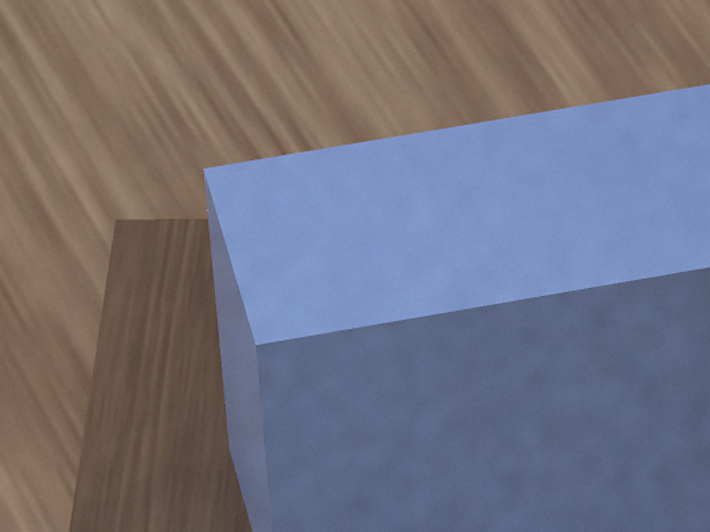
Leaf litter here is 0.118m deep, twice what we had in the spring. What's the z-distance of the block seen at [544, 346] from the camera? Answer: 0.655m
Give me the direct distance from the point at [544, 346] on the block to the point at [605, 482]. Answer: 0.024m
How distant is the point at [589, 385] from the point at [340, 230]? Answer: 0.035m
